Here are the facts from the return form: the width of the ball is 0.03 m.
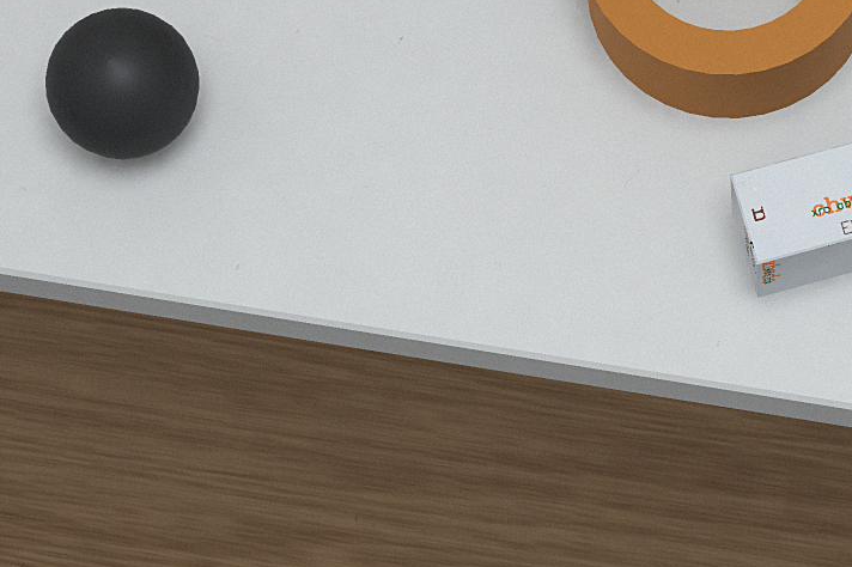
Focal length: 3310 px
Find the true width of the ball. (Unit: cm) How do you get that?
True span = 3.0 cm, as given
Answer: 3.0 cm
